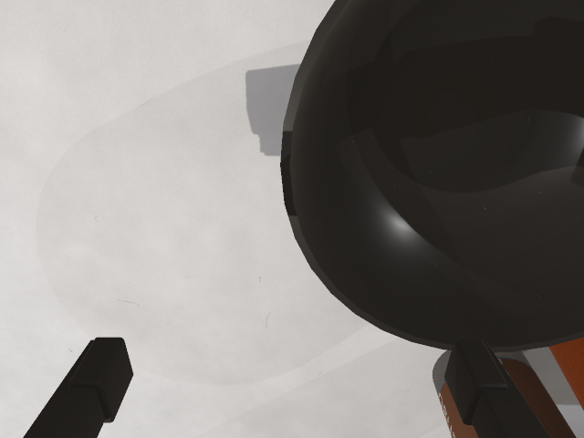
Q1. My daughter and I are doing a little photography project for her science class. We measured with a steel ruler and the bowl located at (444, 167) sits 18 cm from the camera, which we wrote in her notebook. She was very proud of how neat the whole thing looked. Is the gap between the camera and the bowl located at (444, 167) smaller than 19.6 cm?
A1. Yes.

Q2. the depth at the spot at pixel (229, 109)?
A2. The camera is 17.7 cm from the spot at pixel (229, 109).

